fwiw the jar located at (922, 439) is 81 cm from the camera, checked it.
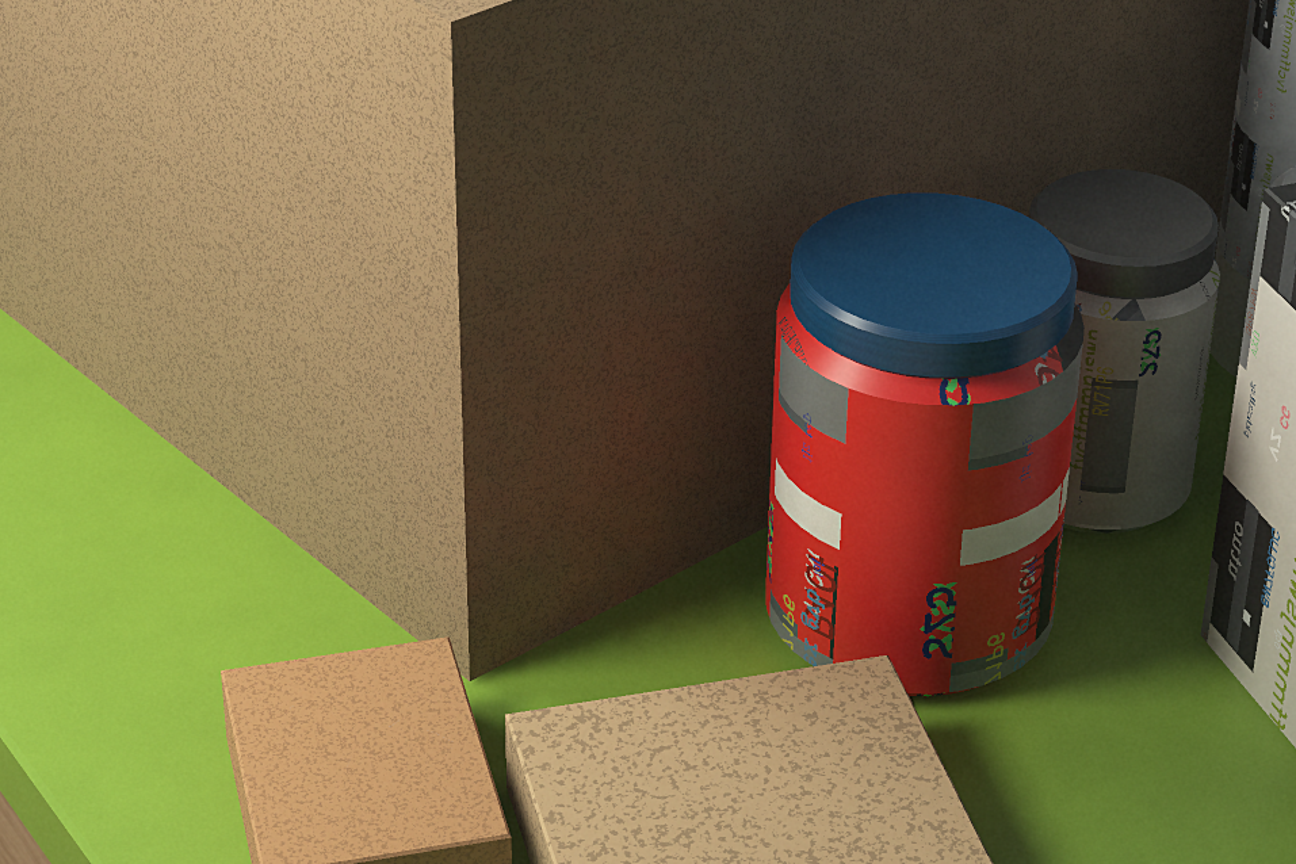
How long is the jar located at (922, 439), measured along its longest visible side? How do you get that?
Depth ~ 81.0 cm (from the question)
Edge pixels: (893, 665), (944, 193)
Span in pixels = sqrt((944 - 893)**2 + (665 - 193)**2) = 475 px
Focal length ~ 2930 px
Physical span = depth * span in pixels / focal length = 81.0 * 475 / 2930 = 13.1 cm
